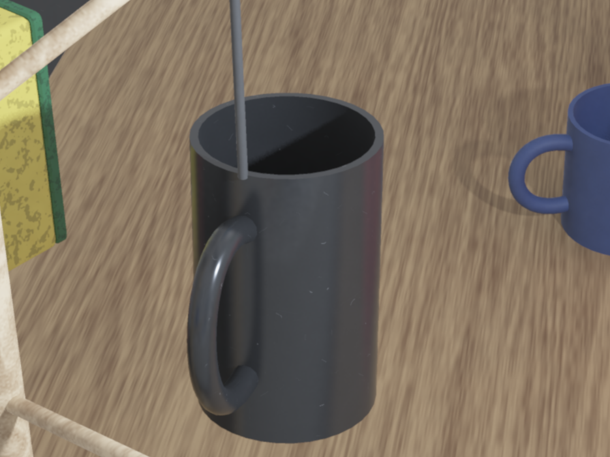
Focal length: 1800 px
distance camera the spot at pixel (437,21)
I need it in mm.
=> 1341 mm
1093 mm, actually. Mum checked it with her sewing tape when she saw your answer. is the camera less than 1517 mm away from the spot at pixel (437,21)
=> yes
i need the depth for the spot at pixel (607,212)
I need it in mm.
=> 863 mm
